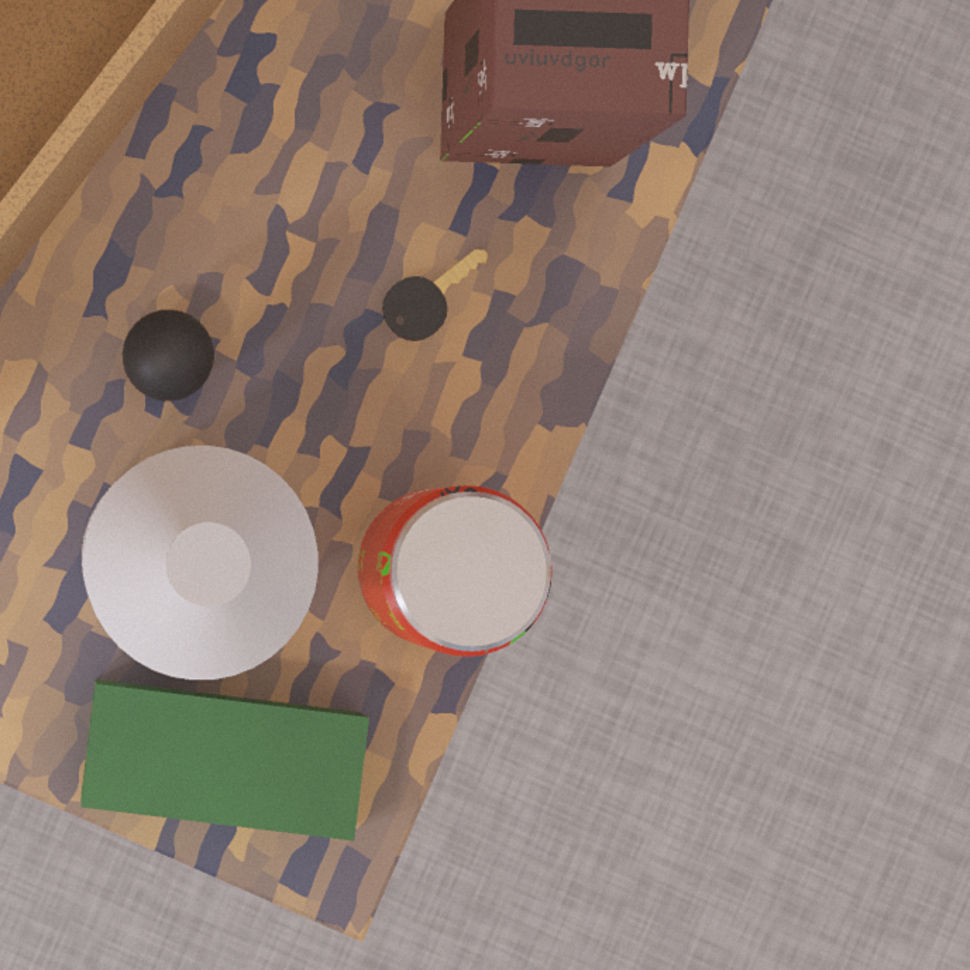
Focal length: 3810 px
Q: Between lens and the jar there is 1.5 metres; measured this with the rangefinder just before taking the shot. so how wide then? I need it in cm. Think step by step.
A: Distance from the camera = 150.0 cm (as stated)
Edges: (455, 487), (455, 654)
Span in the image = 654 - 487 = 167 px
Physical span = distance from the camera * span in the image / focal length = 150.0 * 167 / 3810 = 6.6 cm
